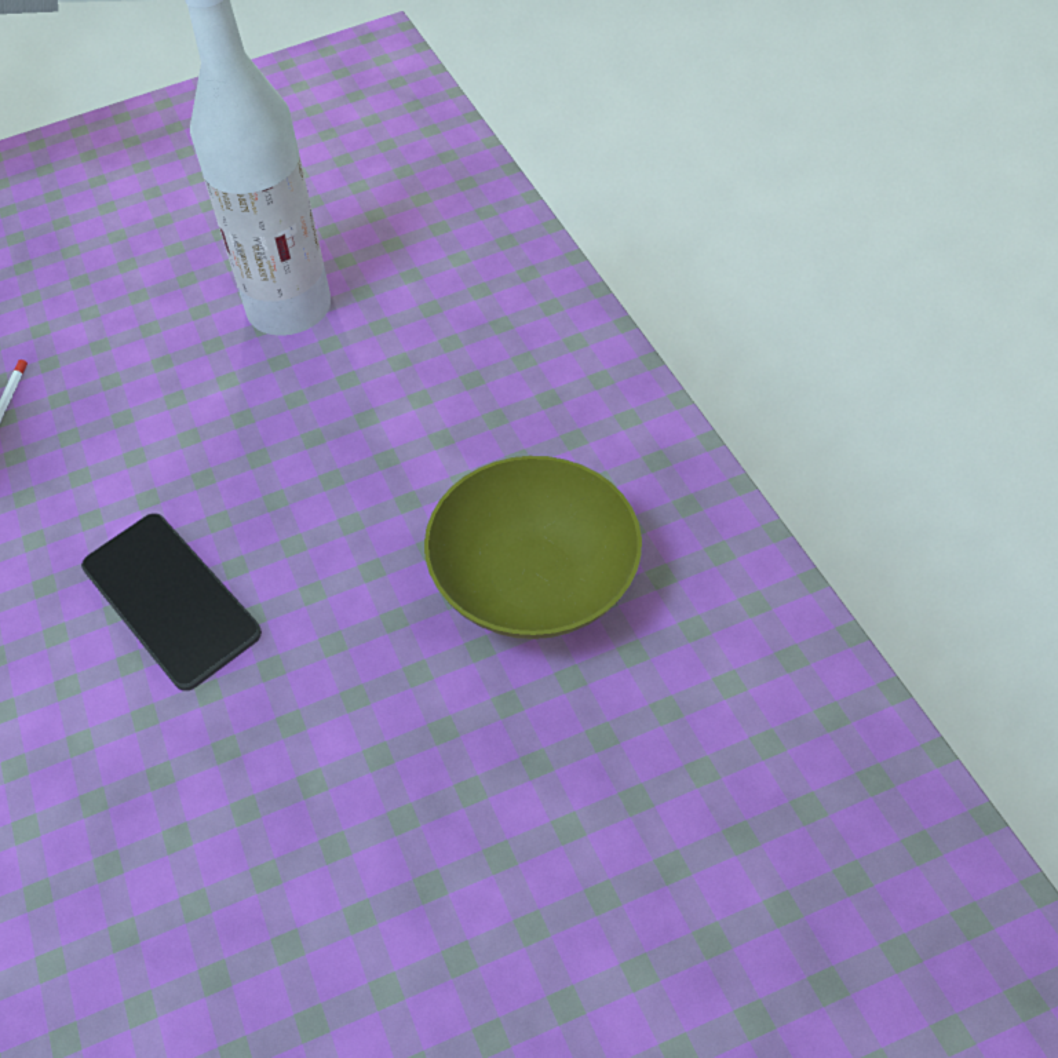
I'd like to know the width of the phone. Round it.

3 in

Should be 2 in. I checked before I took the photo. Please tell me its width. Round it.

Using the given value, 2 in.

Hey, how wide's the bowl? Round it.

4 in wide.

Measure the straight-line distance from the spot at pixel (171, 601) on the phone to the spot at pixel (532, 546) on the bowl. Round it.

7 in

